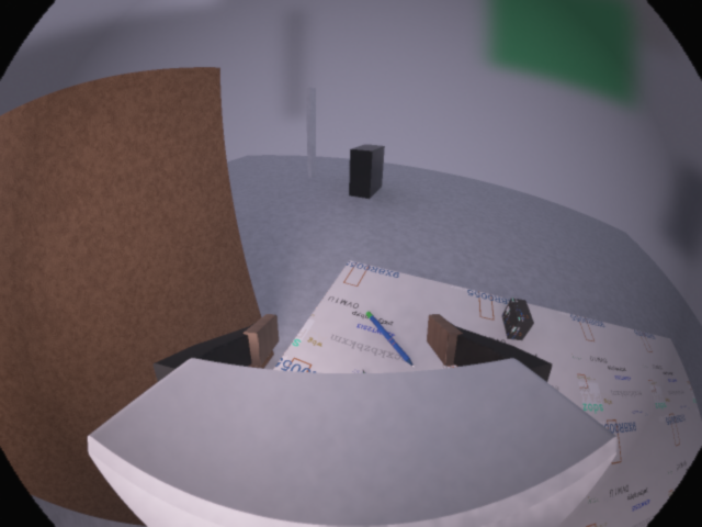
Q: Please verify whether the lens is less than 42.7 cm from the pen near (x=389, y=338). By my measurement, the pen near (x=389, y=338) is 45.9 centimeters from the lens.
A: no
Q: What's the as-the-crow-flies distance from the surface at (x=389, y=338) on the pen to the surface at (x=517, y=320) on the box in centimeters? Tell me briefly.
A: It comes to 28 cm.
